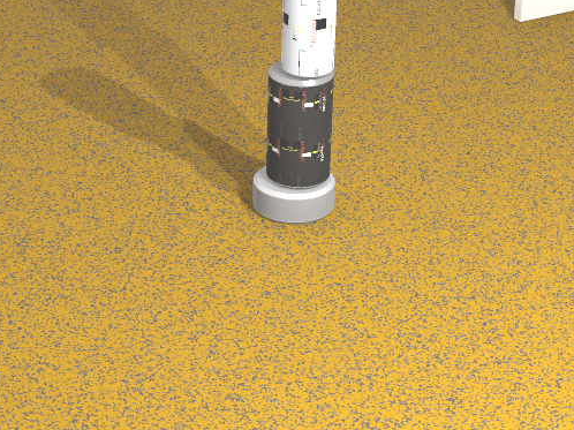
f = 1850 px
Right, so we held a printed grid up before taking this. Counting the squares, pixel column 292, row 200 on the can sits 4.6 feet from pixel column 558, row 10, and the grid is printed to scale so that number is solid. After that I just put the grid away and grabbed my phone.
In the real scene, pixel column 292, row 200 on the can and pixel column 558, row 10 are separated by 4.6 feet, point to point.
